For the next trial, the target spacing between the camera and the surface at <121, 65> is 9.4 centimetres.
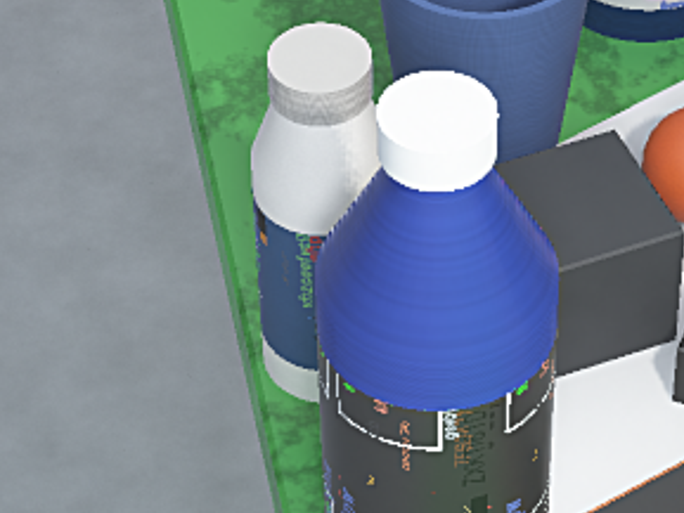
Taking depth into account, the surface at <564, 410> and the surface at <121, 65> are 147.7 centimetres apart.
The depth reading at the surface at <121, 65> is 233.9 centimetres.
